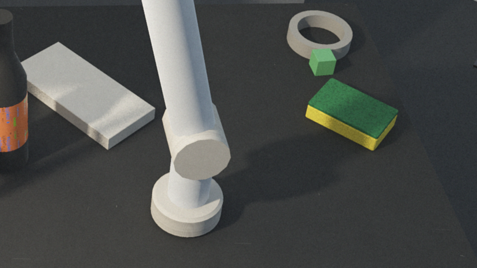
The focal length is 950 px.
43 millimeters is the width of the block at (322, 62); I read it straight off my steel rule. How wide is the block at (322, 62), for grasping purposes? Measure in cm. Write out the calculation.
Physical size ≈ 4.3 cm, as given
Answer: 4.3 cm
